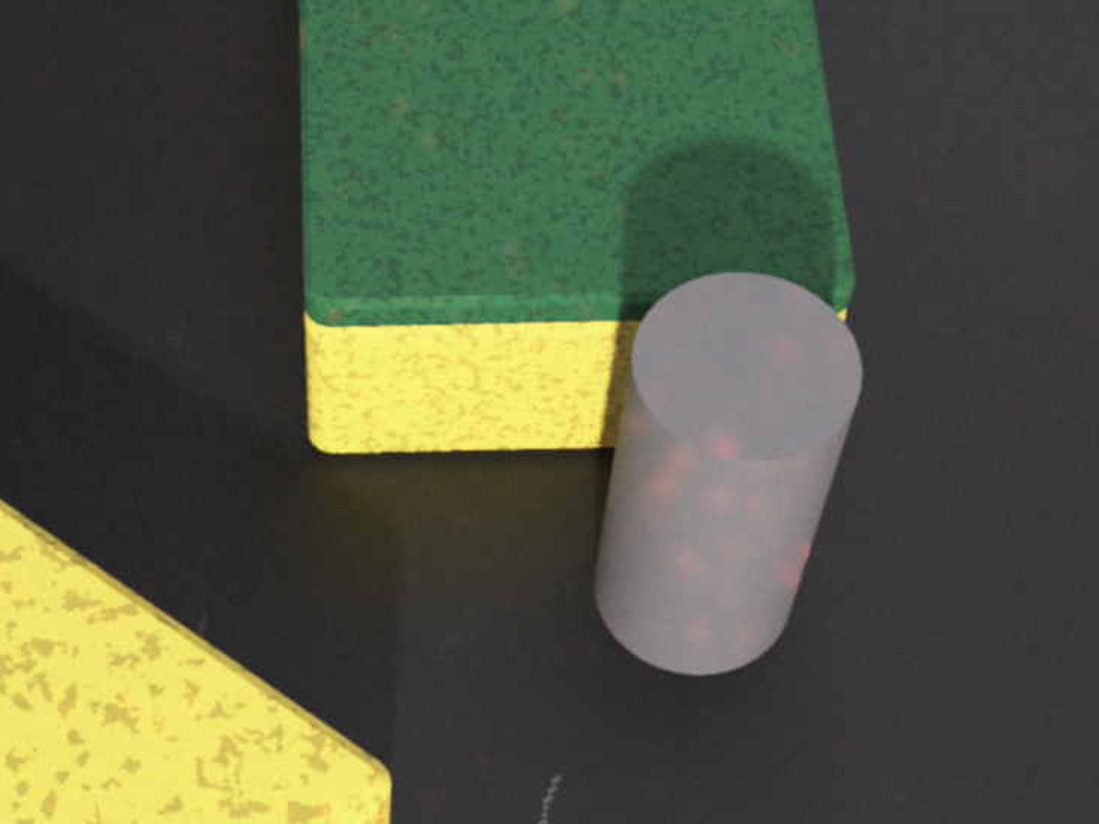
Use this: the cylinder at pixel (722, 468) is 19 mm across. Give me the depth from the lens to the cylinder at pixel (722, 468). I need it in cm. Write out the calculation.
Real span = 1.9 cm (from the question)
Edges: (618, 440), (823, 506)
Span in pixels = sqrt((823 - 618)**2 + (506 - 440)**2) = 215 px
Focal length ~ 2430 px
Distance from the camera = focal length * real span / span in pixels = 2430 * 1.9 / 215 = 21.5 cm
